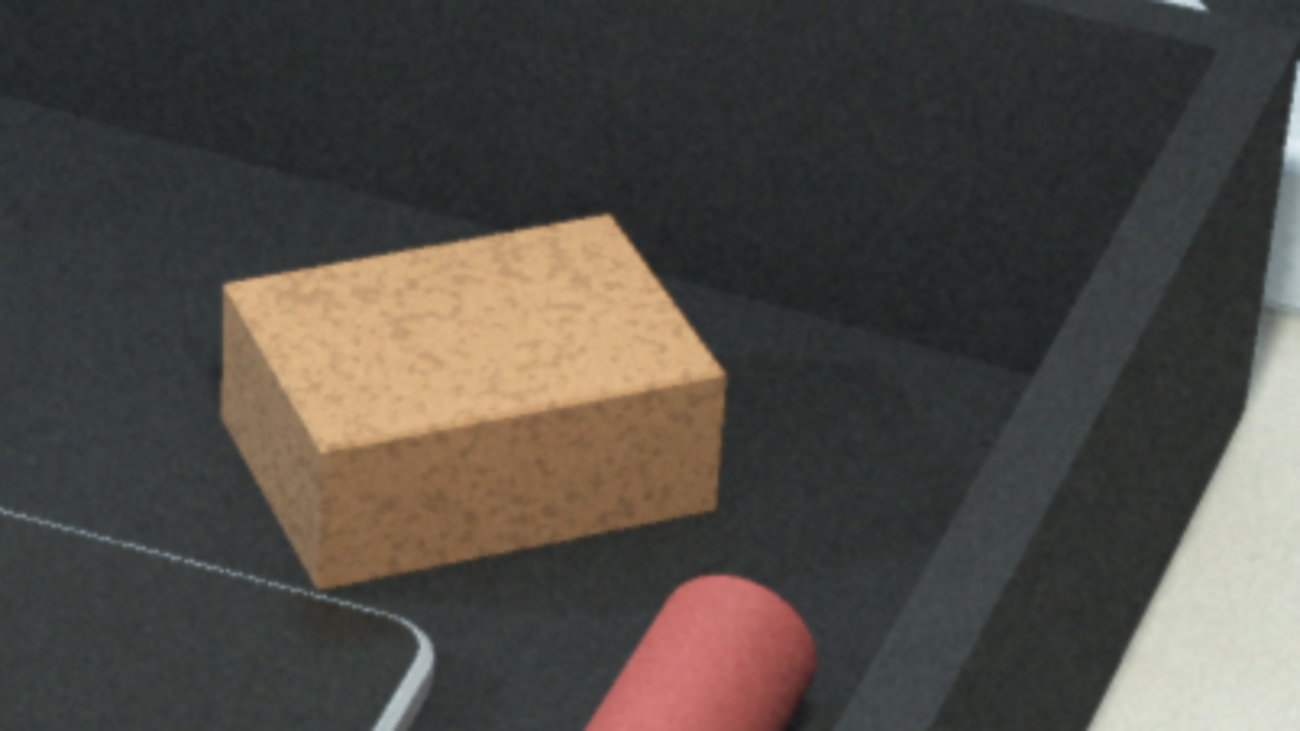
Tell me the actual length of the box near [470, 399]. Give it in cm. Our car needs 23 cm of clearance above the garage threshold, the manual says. 7.8 centimeters
